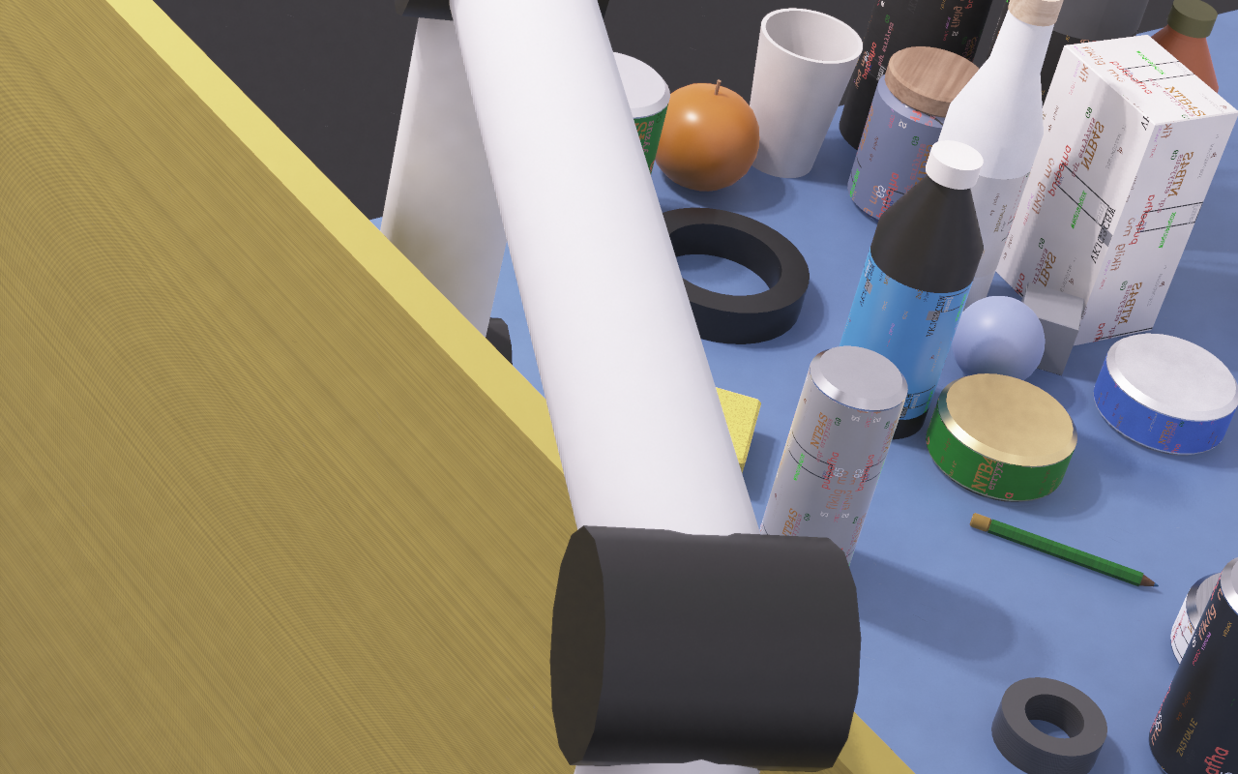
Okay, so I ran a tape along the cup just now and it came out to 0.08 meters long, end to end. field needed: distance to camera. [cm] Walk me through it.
Physical span ≈ 8.0 cm (as stated)
Endpoints: (791, 177), (815, 12)
Span in pixels = √((815 - 791)² + (177 - 12)²) = 167 px
Focal length ≈ 2600 px
Depth = focal length · physical span / span in pixels = 2600 · 8.0 / 167 = 124.6 cm
